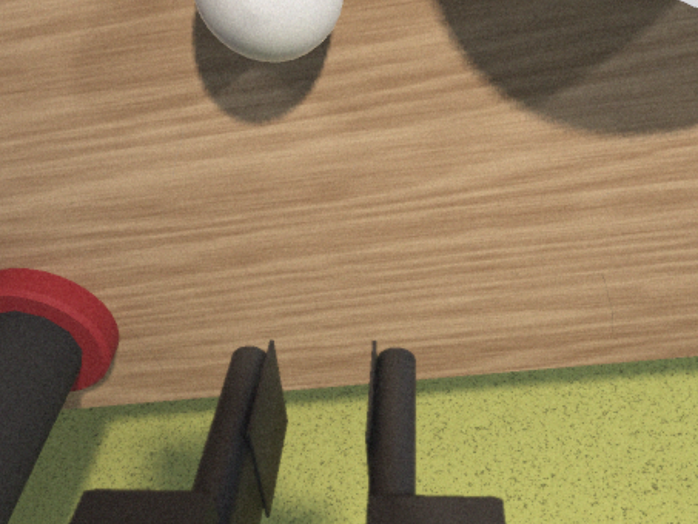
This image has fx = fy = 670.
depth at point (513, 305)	39 centimeters.
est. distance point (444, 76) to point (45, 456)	68 centimeters.
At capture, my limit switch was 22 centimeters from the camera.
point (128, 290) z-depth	40 centimeters.
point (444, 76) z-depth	30 centimeters.
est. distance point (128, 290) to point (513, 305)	23 centimeters.
